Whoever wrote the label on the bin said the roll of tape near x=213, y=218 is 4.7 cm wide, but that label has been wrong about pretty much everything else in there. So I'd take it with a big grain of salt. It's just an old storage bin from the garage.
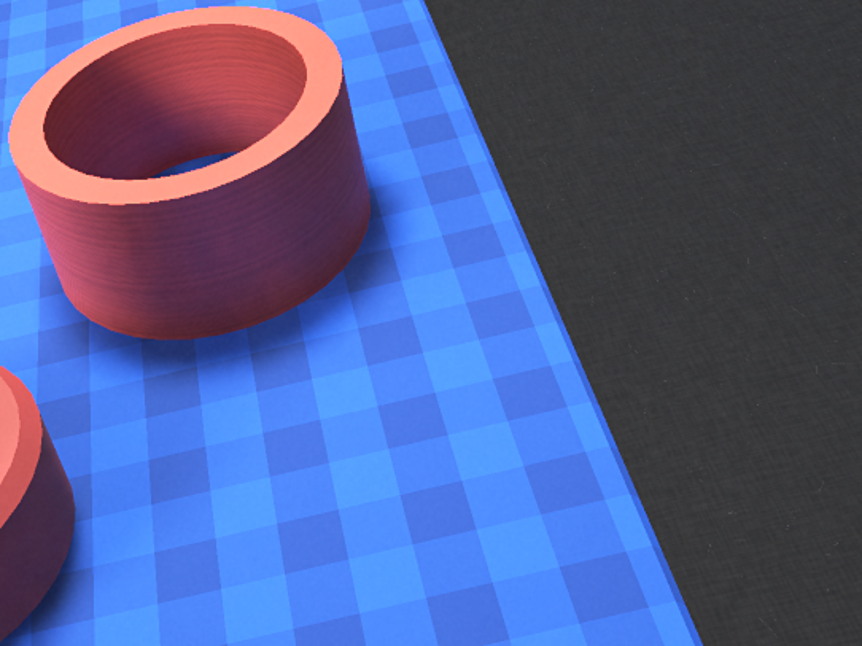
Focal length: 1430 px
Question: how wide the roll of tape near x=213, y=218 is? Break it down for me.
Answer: Depth ≈ 39.1 cm
Endpoints: (40, 225), (354, 121)
Apparent size = sqrt((354 - 40)^2 + (225 - 121)^2) = 331 px
Real size = depth * apparent size / focal length = 39.1 * 331 / 1430 = 9.1 cm
